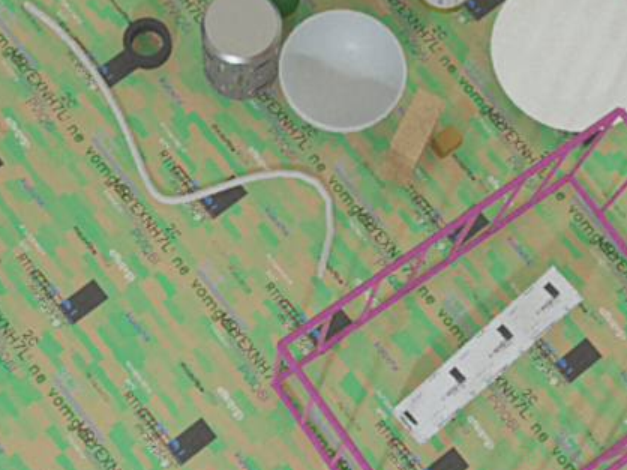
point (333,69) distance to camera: 1.48 m
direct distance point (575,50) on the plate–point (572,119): 0.08 m
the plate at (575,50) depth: 1.49 m
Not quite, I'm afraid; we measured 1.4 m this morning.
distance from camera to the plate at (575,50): 1.4 m
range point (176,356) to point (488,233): 0.3 m
